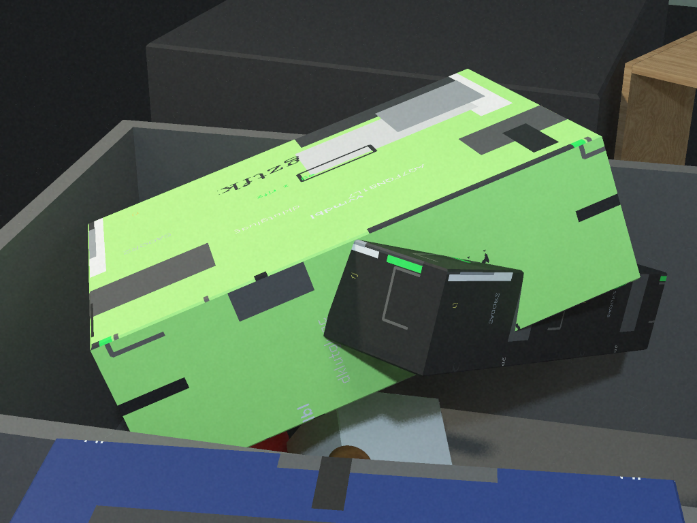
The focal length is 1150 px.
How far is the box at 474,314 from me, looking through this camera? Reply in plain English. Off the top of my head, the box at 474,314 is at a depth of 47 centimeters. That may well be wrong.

Roughly 41.3 centimeters from the viewpoint.

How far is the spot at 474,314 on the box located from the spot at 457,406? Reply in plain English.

About 29.4 centimeters.

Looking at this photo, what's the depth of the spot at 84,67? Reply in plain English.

It's about 385.9 centimeters away.

